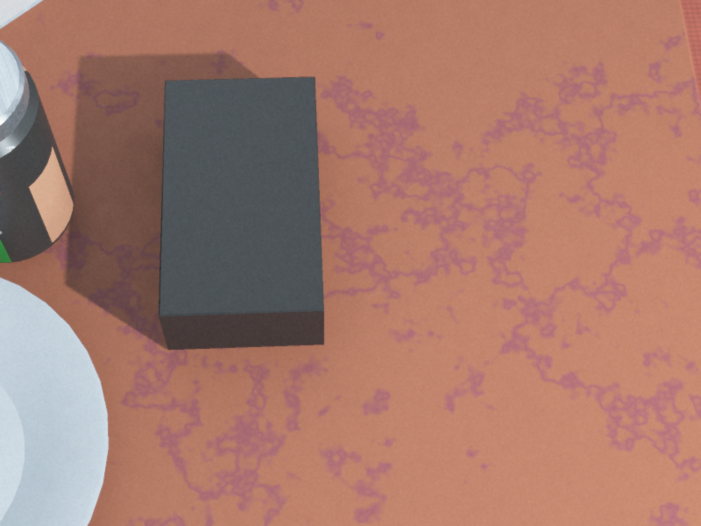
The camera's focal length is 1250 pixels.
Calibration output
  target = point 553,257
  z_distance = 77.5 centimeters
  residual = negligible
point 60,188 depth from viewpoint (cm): 74
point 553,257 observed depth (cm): 77.5
